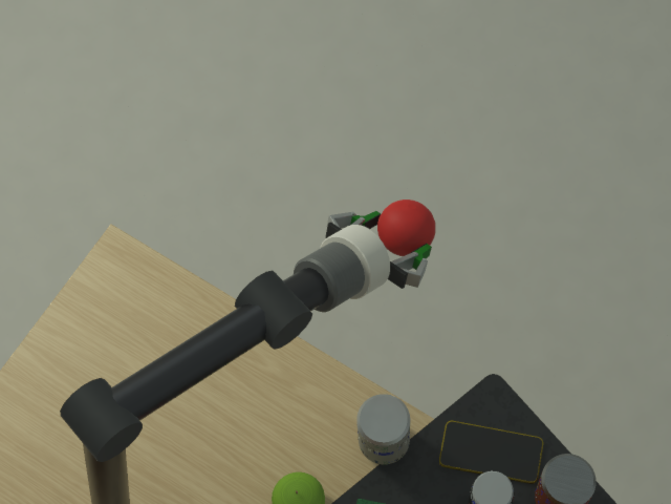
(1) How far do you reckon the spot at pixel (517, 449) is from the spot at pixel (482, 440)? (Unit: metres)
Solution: Around 0.05 meters
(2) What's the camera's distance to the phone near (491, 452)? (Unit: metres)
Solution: Around 2.14 meters
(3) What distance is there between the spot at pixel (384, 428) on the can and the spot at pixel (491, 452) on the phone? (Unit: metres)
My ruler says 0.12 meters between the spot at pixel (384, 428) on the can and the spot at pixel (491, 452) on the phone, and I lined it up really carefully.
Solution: 0.12 meters
